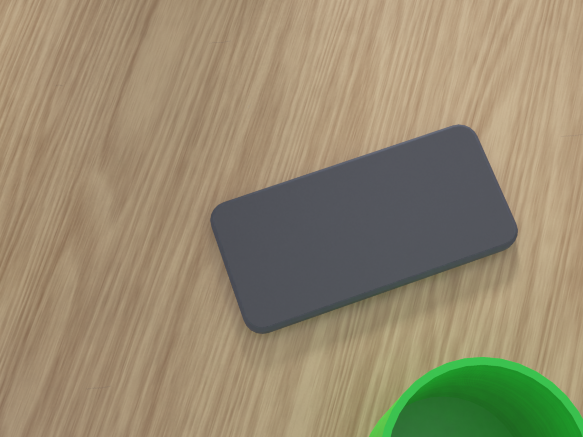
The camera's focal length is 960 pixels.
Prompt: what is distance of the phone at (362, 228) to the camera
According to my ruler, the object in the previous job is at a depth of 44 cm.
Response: 47.4 cm

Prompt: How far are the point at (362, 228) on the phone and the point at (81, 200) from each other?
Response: 14.3 cm

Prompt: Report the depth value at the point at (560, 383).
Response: 46 cm

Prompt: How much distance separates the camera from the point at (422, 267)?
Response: 46.8 cm

